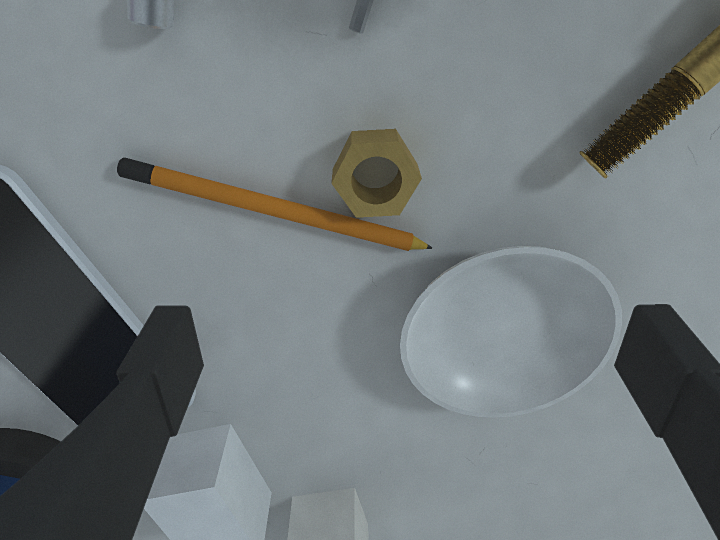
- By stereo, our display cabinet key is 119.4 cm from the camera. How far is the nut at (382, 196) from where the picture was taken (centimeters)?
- About 21.8 cm.
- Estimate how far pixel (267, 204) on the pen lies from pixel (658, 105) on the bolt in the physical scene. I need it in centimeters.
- About 16 cm.
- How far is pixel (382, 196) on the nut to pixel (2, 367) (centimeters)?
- About 23.4 cm.
